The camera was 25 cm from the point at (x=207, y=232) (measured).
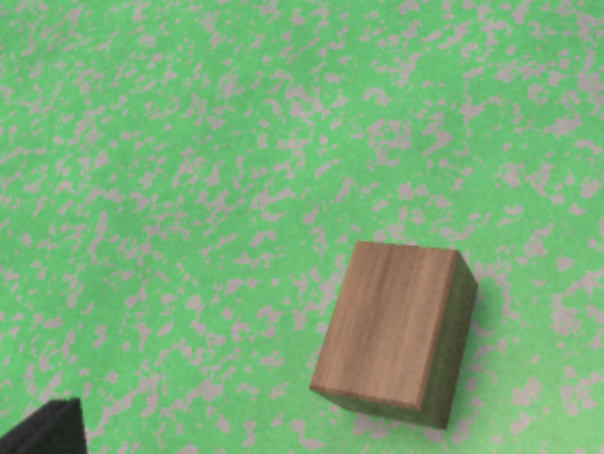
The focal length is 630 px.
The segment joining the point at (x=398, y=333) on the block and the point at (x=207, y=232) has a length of 10.8 cm.
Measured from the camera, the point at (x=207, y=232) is 25 cm away.
